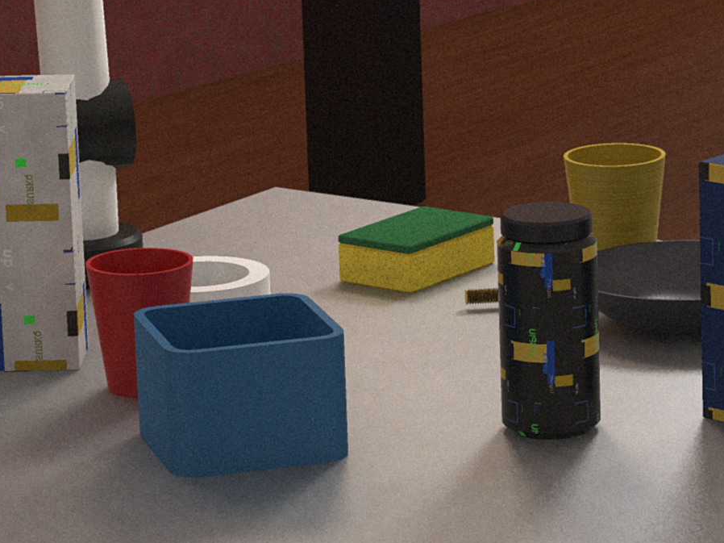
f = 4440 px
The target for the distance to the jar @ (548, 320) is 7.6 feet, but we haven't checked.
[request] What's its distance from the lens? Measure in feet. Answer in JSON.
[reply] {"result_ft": 9.7}
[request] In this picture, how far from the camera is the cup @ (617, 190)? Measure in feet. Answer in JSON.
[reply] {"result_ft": 10.9}
